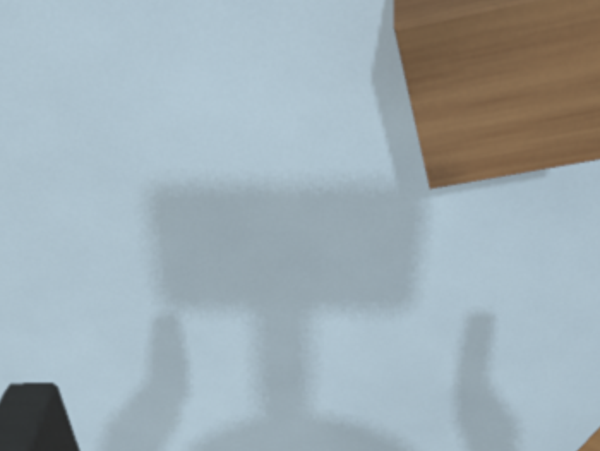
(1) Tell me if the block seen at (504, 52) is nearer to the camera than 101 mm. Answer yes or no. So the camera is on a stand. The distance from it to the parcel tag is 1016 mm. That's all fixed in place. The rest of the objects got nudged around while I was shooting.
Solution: no
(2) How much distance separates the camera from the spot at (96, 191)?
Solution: 200 mm
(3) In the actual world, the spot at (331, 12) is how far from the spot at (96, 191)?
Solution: 75 mm
